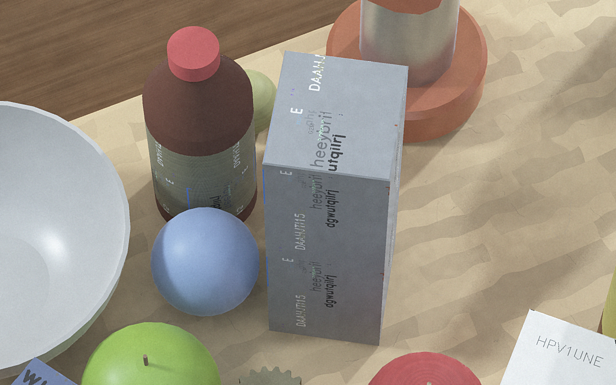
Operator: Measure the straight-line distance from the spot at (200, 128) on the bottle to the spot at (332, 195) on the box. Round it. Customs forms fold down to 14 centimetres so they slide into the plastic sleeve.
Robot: roughly 12 centimetres
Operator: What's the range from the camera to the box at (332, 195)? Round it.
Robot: The depth is 105 centimetres.
